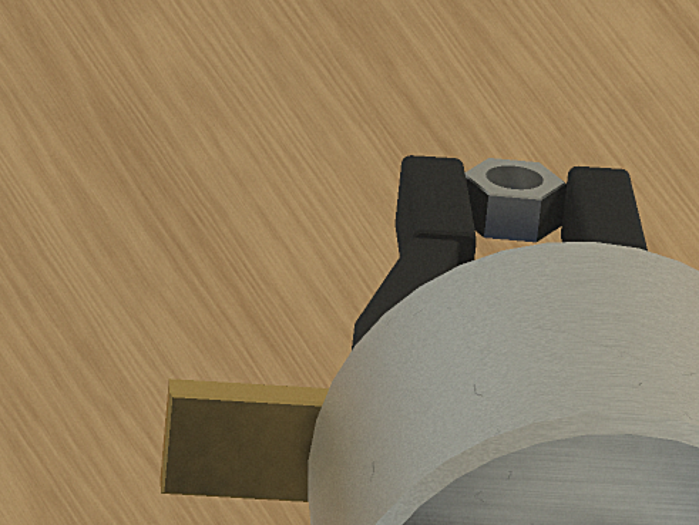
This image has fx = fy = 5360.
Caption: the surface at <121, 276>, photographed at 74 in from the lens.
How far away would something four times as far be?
296 in
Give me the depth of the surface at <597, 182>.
27.2 in
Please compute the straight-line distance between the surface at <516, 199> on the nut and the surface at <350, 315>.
46.7 in
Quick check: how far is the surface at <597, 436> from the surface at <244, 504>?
49.2 in
